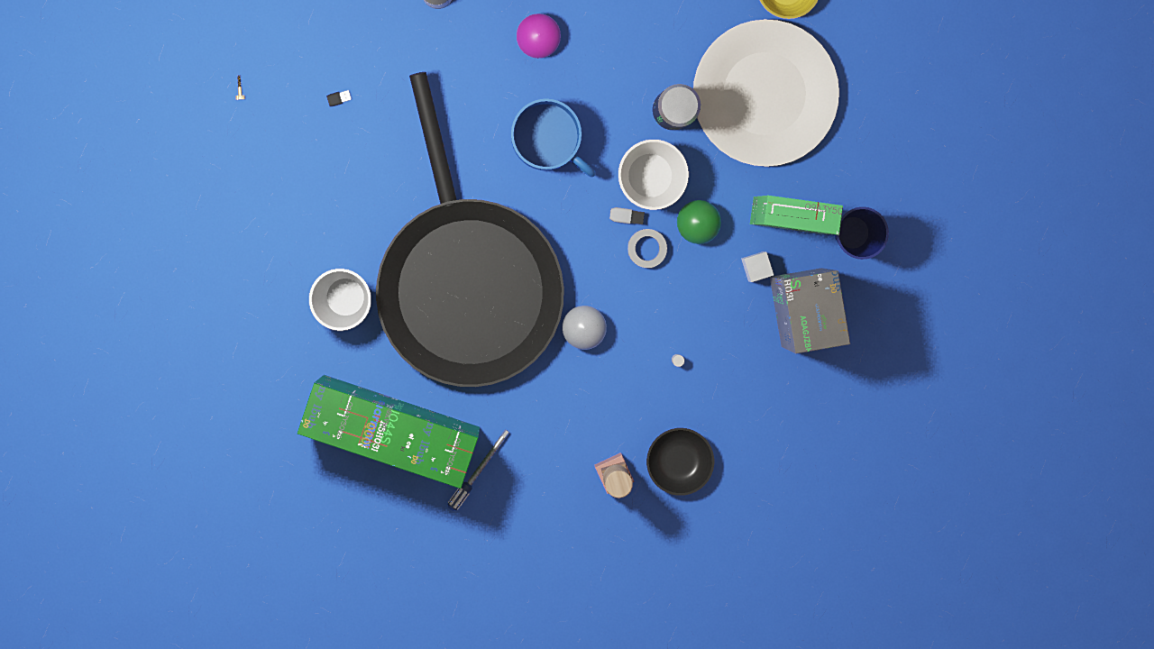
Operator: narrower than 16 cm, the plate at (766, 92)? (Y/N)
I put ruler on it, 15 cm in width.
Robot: Y
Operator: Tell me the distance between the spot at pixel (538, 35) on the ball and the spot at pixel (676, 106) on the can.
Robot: 18 cm
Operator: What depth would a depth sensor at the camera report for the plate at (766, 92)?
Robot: 272 cm
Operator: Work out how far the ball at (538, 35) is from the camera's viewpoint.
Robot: 267 cm
